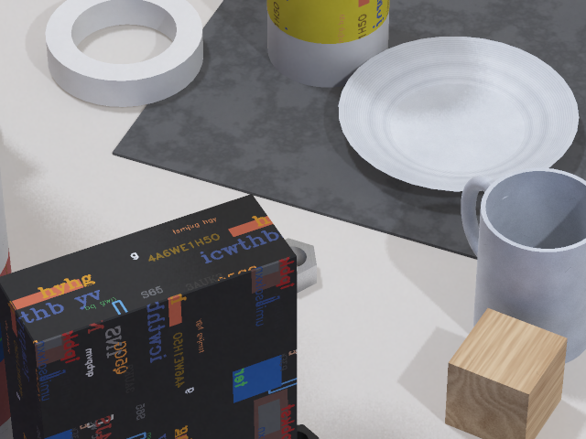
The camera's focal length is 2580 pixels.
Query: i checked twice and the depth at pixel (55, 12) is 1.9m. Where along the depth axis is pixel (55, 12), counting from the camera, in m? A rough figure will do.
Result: 1.9m
